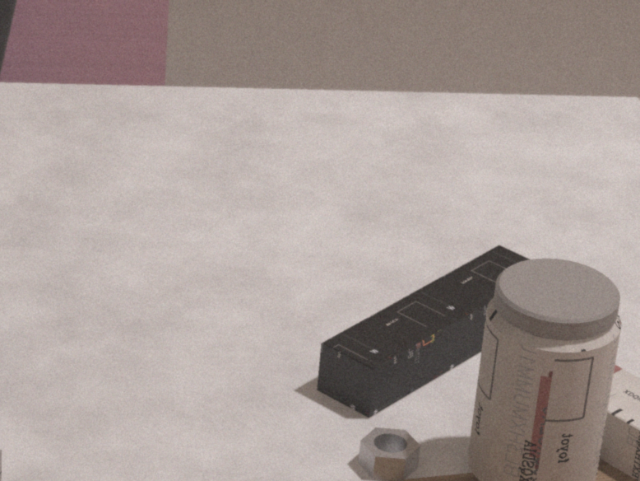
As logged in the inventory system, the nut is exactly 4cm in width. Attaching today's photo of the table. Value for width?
It's 4cm.
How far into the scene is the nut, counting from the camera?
Depth: 171cm.
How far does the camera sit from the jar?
The camera is 164cm from the jar.
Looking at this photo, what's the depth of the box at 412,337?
180cm from the camera.
